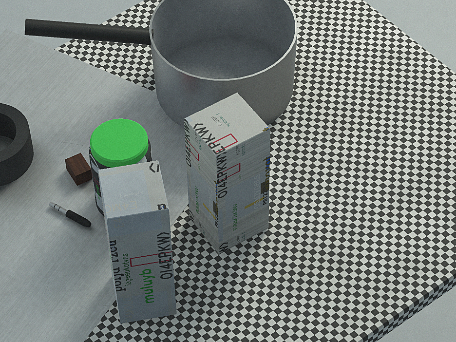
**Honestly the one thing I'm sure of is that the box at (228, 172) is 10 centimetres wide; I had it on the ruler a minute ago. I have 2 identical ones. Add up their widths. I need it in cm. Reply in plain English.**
It works out to 20 centimetres.

